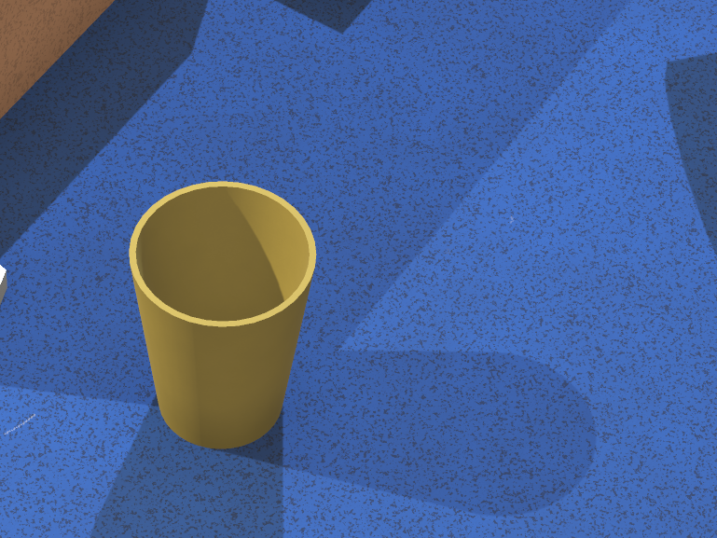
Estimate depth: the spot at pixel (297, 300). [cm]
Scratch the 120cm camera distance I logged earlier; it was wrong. about 158 cm
